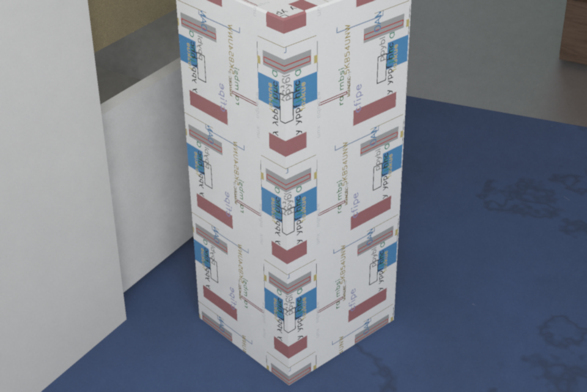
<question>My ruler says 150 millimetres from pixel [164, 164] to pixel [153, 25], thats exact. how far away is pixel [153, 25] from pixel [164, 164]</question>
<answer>That's given as 150 millimetres.</answer>
